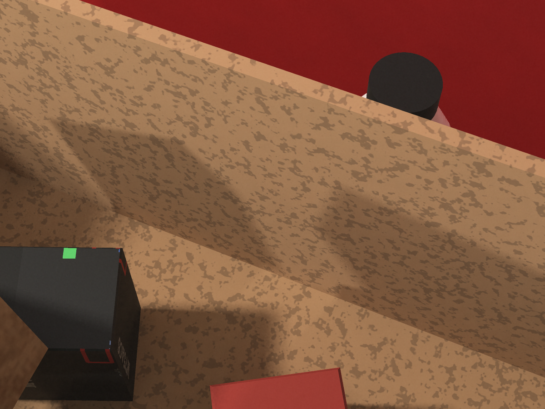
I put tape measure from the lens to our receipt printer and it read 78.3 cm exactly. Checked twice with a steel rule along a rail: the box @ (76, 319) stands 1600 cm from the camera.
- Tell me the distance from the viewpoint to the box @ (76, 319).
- That 1600 cm doesn't fit this picture. I'd estimate 42.2 cm.
